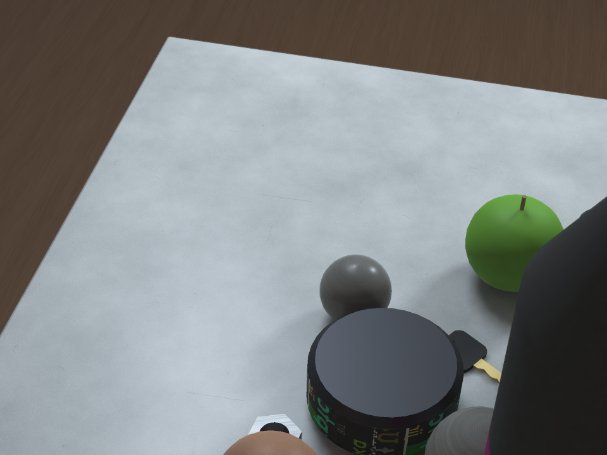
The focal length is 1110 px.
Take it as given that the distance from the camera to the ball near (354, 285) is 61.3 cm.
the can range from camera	56.9 cm
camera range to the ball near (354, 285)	61.3 cm
